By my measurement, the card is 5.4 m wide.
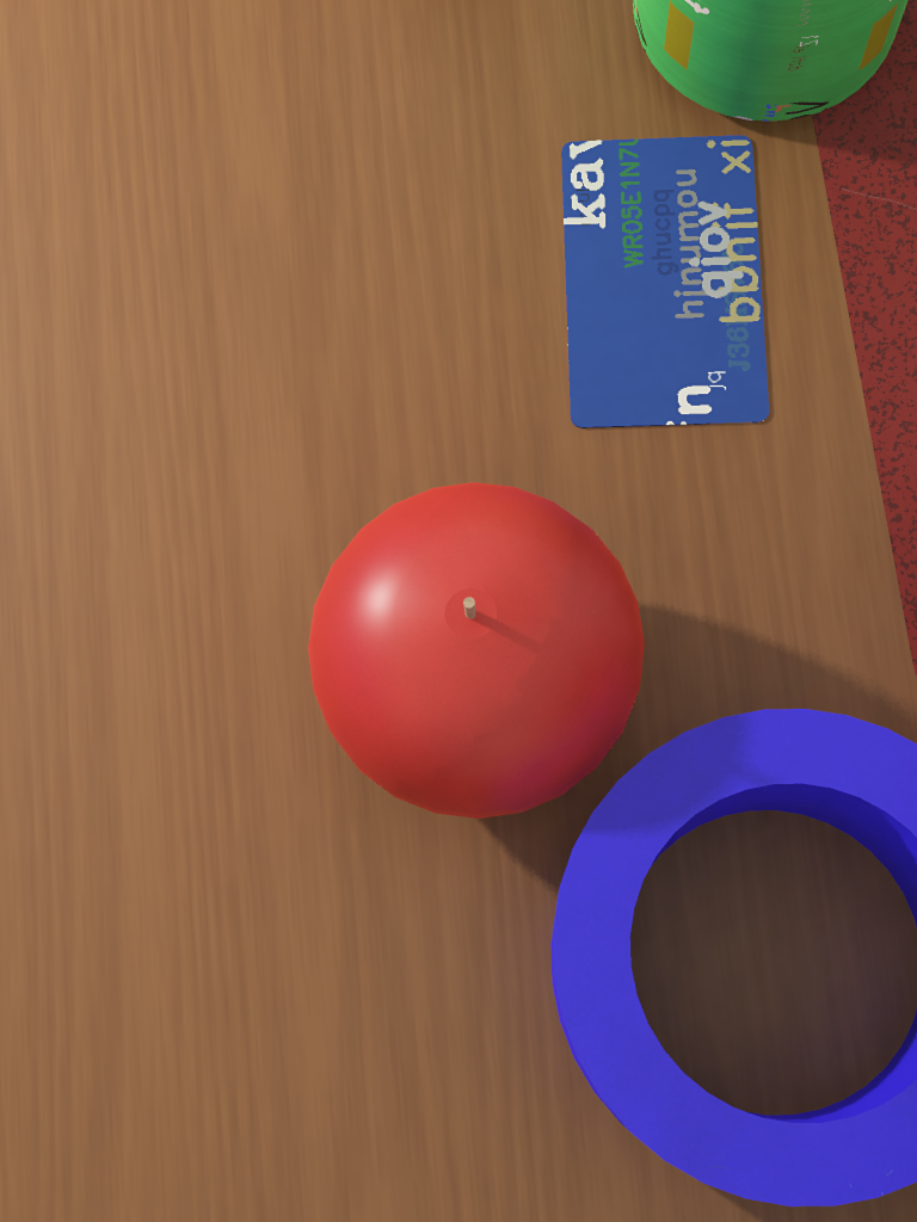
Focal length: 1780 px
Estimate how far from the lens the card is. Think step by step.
5.4 m can't be right, so I'll go by the picture.
Real size ≈ 5.4 cm
Endpoints: (567, 285), (760, 278)
Size in pixels = √((760 - 567)² + (285 - 278)²) = 193 px
Depth = focal length × real size / size in pixels = 1780 × 5.4 / 193 = 49.8 cm
